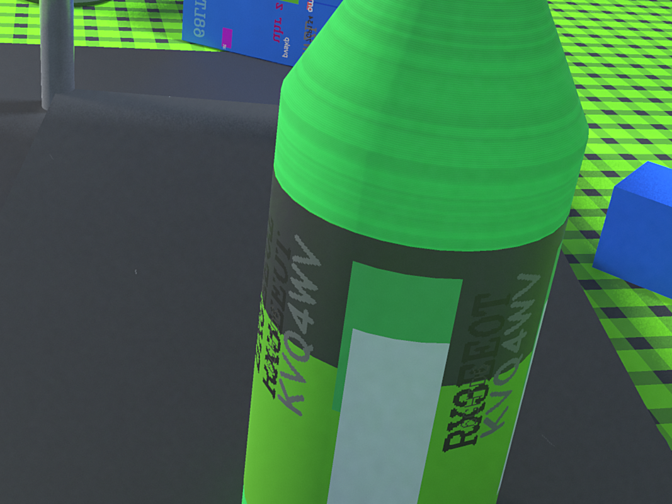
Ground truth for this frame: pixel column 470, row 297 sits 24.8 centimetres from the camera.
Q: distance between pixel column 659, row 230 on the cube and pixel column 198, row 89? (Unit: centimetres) 33.2 centimetres.
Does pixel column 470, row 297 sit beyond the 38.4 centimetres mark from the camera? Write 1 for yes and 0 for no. 0
